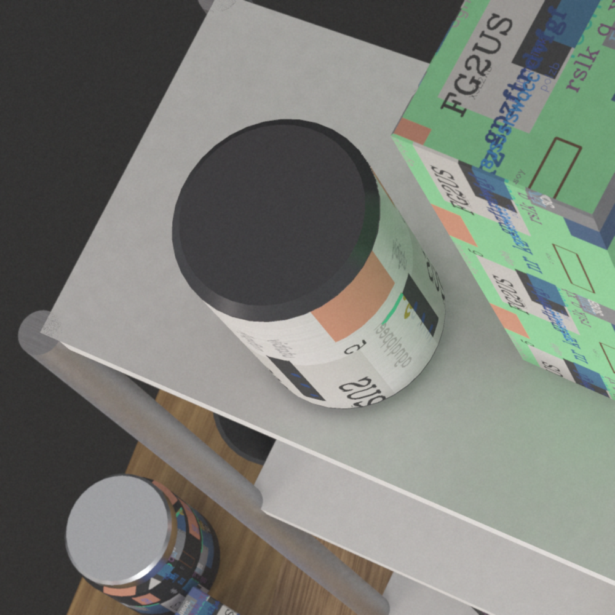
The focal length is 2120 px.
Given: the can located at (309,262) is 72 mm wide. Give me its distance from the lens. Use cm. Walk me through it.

True size = 7.2 cm (as stated)
Edges: (237, 336), (387, 193)
Size in pixels = √((387 − 237)² + (336 − 193)²) = 207 px
Distance from the camera = focal length × true size ÷ size in pixels = 2120 × 7.2 ÷ 207 = 73.7 cm
